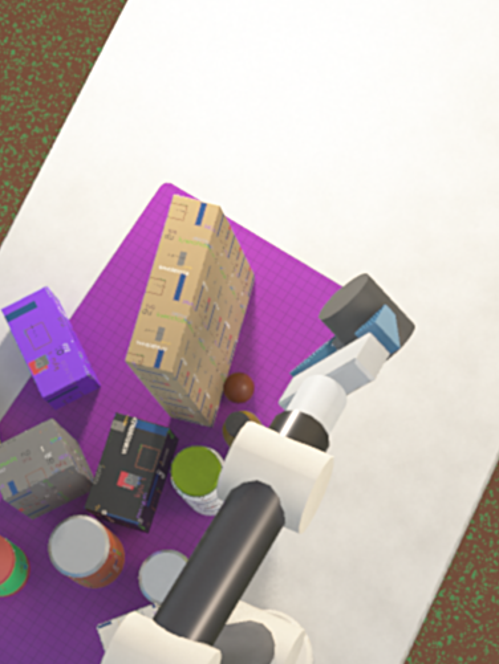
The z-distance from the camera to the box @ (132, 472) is 2.7 m.
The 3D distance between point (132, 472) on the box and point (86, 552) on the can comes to 0.12 m.
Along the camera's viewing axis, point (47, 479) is 2.63 m out.
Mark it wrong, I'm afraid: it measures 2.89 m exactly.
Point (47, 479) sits 2.89 m from the camera.
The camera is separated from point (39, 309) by 3.04 m.
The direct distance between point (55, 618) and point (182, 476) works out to 0.29 m.
